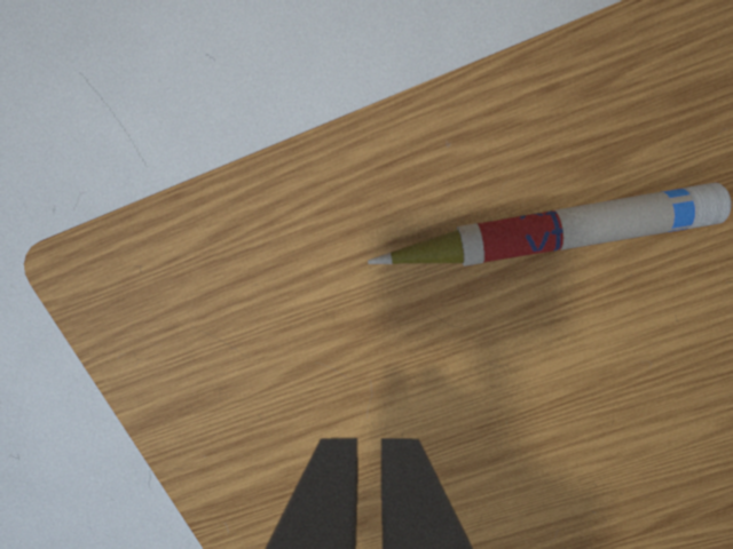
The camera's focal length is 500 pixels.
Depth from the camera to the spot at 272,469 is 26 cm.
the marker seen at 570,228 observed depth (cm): 20.1
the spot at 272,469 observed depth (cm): 26
